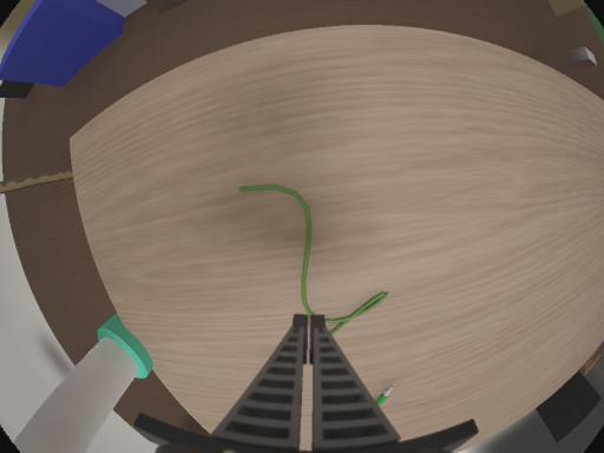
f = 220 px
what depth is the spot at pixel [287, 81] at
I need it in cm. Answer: 12.5 centimetres.
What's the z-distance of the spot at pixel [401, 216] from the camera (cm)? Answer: 14.5 centimetres.
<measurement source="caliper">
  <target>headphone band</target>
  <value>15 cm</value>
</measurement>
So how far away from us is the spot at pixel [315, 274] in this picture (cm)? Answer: 16 centimetres.
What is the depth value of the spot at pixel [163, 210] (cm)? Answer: 15.3 centimetres.
